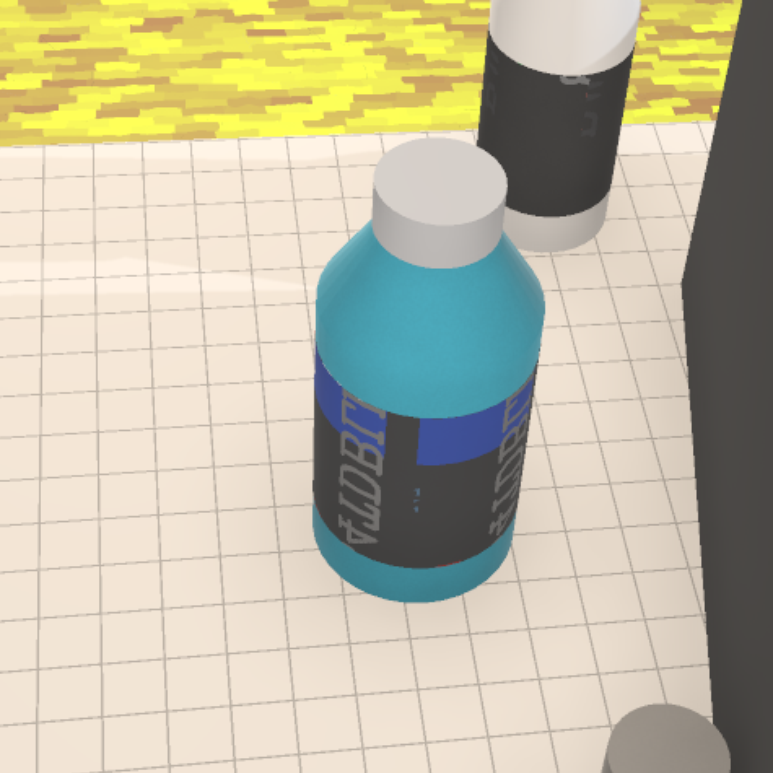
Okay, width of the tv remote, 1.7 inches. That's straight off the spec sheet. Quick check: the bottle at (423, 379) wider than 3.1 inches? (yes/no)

No

